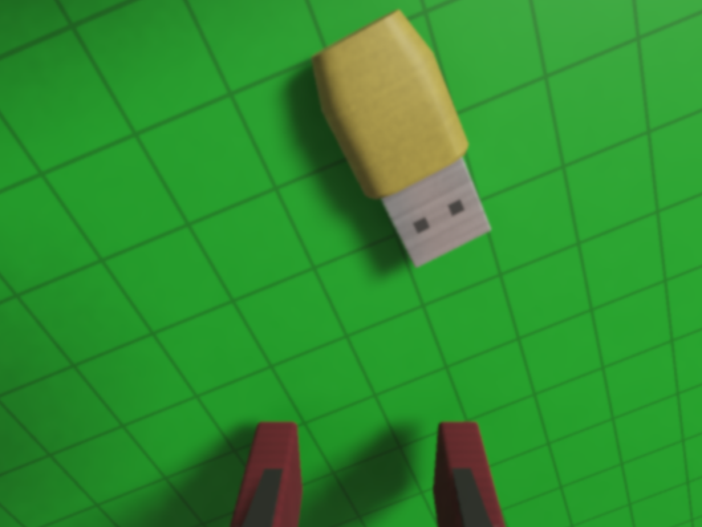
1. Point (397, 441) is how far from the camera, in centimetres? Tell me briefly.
Around 9.6 cm.
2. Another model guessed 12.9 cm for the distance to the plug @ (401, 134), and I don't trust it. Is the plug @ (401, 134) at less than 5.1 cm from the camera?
Nope.
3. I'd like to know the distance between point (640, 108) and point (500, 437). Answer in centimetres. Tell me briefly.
~6.2 cm
